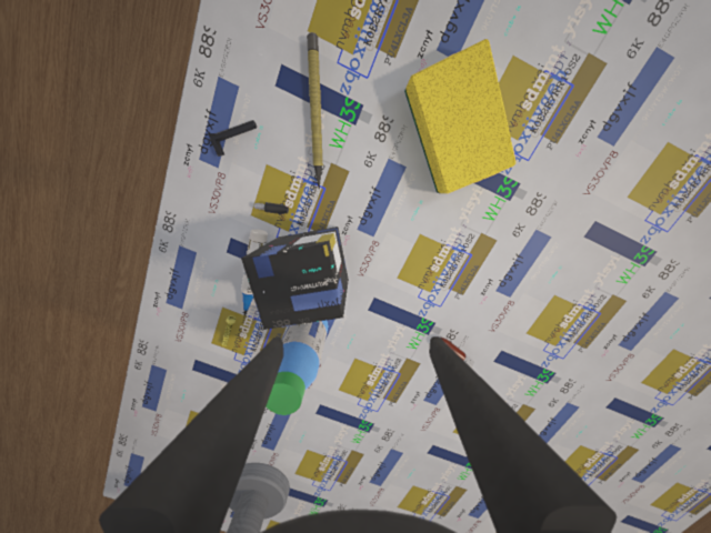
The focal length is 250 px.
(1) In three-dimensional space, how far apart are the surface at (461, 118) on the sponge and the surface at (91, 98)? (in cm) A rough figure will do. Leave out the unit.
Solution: 154
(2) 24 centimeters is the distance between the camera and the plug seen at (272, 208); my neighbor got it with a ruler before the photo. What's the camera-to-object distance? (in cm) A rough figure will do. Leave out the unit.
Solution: 24
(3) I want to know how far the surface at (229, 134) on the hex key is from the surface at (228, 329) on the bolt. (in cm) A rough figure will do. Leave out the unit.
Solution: 20
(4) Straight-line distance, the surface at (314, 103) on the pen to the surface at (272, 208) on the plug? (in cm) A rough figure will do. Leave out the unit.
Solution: 10
